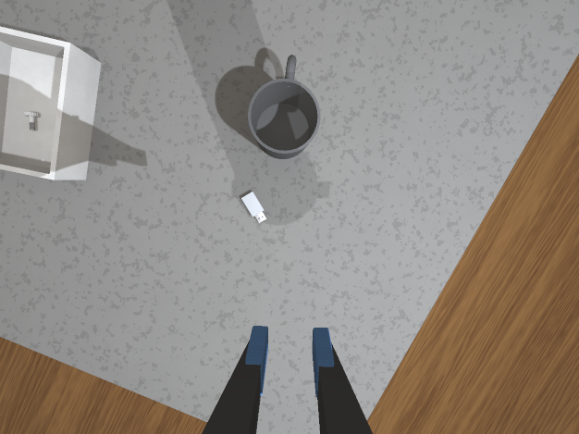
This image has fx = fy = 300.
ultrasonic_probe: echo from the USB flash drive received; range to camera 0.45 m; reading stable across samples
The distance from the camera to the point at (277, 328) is 0.44 m.
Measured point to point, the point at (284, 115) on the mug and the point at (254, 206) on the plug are 0.13 m apart.
